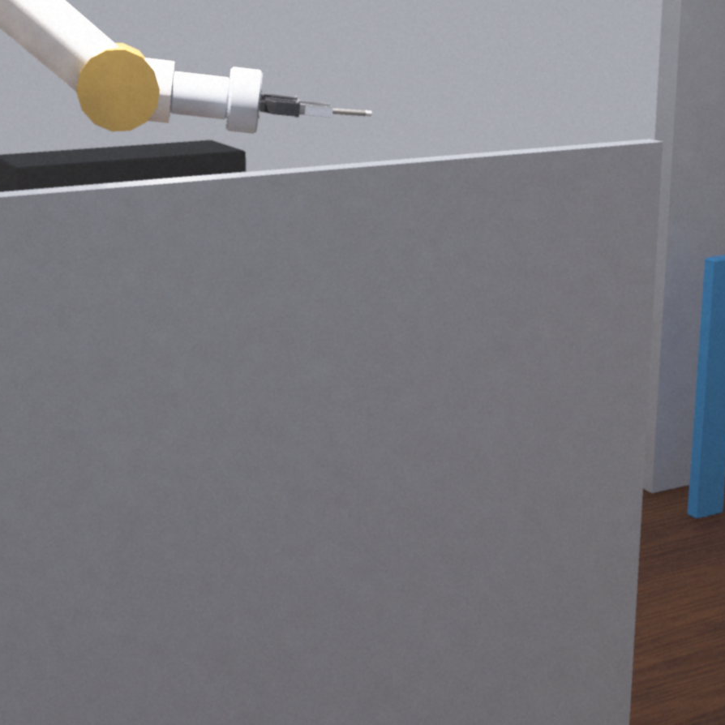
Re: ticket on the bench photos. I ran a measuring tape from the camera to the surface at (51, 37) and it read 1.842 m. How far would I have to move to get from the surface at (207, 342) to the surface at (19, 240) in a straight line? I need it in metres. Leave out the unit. 0.185
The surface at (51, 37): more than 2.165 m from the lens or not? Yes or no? No.
